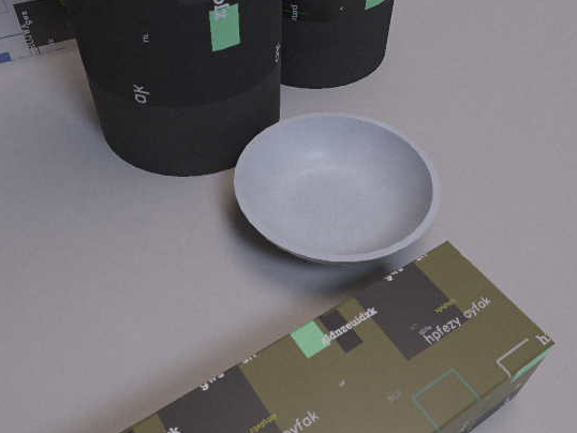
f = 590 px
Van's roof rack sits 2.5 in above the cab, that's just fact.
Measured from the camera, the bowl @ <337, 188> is 10.2 in away.
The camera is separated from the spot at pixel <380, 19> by 11.7 in.
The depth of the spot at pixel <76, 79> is 12.2 in.
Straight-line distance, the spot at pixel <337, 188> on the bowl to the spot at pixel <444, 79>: 4.3 in.
